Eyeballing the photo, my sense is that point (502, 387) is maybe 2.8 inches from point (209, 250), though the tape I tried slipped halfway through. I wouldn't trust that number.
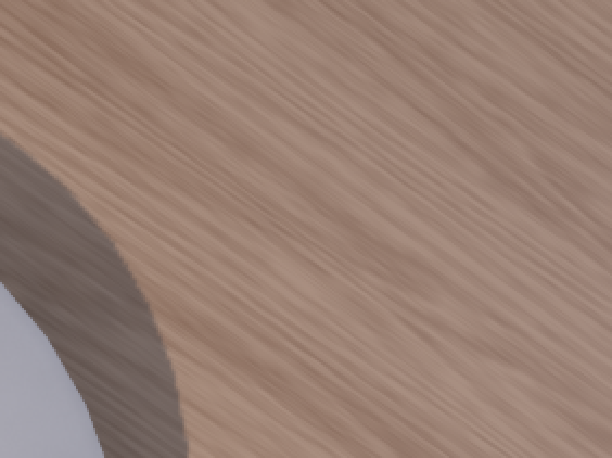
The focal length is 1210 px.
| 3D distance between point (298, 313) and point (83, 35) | 3.2 inches |
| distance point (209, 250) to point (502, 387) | 3 inches |
